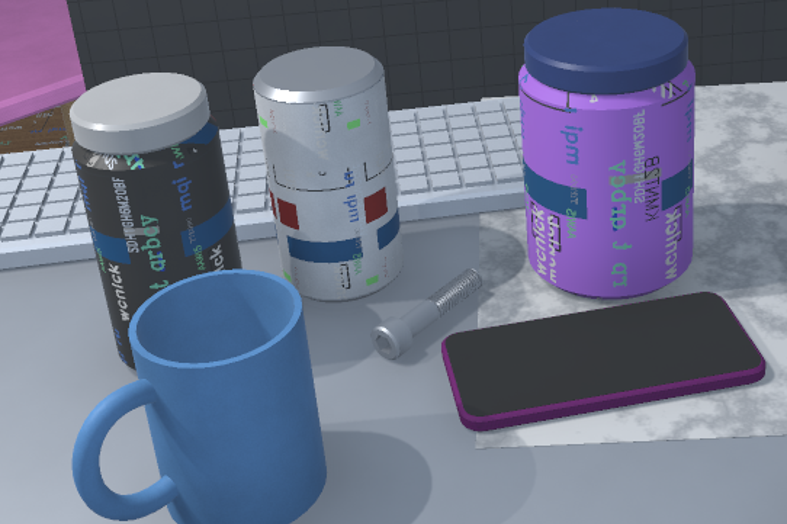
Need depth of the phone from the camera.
0.583 meters

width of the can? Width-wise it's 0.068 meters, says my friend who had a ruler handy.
0.068 meters

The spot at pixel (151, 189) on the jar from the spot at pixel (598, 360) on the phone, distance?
0.237 meters

